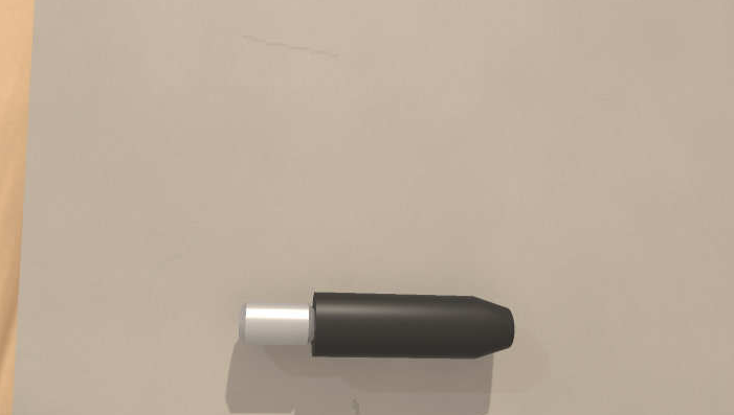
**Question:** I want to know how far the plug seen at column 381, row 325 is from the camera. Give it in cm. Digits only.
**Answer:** 11.6

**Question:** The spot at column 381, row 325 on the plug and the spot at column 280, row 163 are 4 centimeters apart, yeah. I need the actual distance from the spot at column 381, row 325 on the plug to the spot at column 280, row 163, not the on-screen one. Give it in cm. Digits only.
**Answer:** 4

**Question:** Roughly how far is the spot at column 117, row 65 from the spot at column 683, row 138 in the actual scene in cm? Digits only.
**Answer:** 12.6

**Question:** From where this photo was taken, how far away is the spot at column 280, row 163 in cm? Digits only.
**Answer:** 13.1

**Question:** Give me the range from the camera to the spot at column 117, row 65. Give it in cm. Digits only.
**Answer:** 12.8

